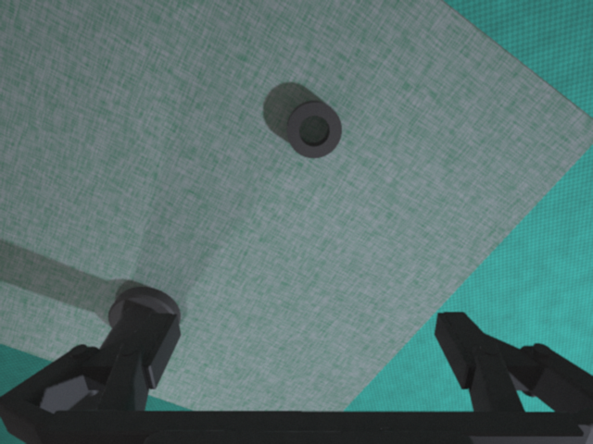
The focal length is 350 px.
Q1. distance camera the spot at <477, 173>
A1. 413 millimeters.

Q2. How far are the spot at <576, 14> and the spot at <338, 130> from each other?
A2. 929 millimeters.

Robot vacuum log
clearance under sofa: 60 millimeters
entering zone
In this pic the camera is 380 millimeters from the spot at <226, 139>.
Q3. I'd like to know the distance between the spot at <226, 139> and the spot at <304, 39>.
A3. 126 millimeters.

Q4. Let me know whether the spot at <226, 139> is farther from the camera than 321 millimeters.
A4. Yes.

